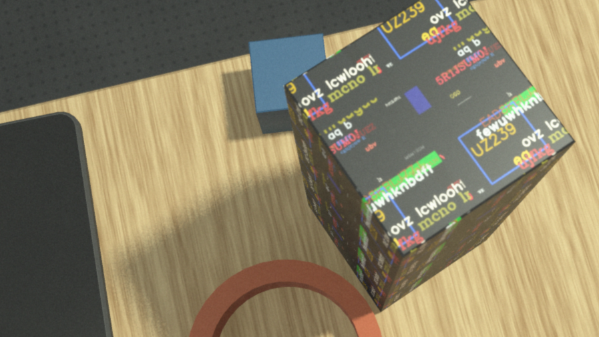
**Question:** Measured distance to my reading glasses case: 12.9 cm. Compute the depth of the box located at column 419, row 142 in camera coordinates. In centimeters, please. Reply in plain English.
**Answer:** The box located at column 419, row 142 has a depth from the camera of 28.7 cm.

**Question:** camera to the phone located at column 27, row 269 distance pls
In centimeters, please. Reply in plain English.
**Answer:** Relative to the camera, the phone located at column 27, row 269 sits at a depth of 47.3 cm.

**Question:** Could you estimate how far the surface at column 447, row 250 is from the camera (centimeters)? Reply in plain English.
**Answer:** The surface at column 447, row 250 sits 36.4 cm from the camera.

